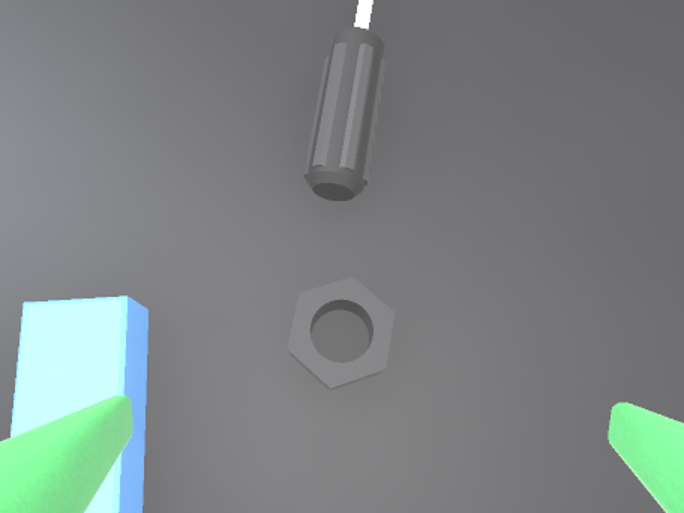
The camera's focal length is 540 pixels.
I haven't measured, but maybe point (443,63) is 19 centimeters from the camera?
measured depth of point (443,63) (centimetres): 22.6
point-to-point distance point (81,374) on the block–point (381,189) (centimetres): 12.1
